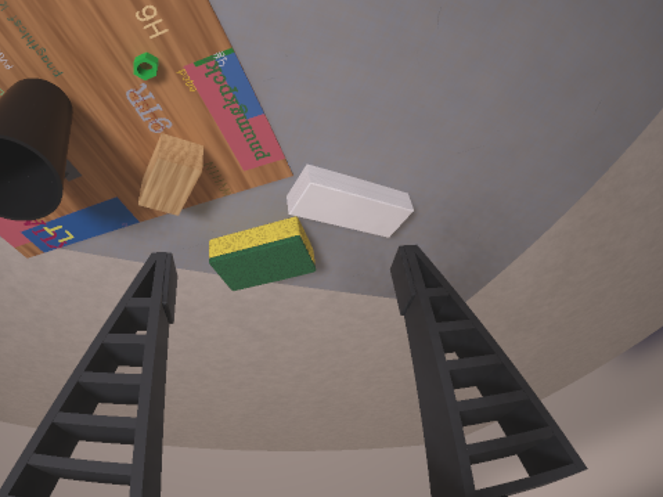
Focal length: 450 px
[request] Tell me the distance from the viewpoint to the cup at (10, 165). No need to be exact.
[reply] The camera is 27 cm from the cup at (10, 165).
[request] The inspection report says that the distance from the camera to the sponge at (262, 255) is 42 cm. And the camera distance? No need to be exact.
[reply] It's 42 cm.
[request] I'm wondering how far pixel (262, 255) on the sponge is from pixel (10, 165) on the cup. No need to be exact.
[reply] Straight line: 24 cm.
